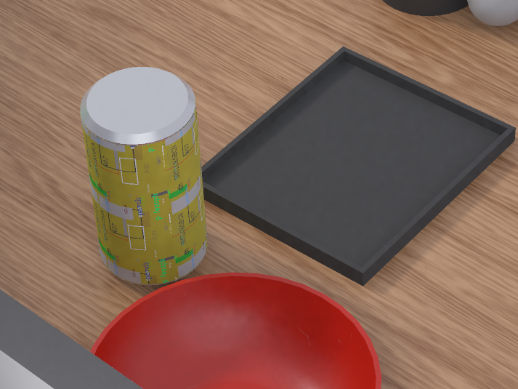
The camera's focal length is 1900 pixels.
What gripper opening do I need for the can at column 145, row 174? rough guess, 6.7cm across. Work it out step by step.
Distance: about 110.1 cm
Edges: (90, 180), (201, 171)
Apparent size = sqrt((201 - 90)^2 + (180 - 171)^2) = 111 px
Actual size = distance * apparent size / focal length = 110.1 * 111 / 1900 = 6.4 cm
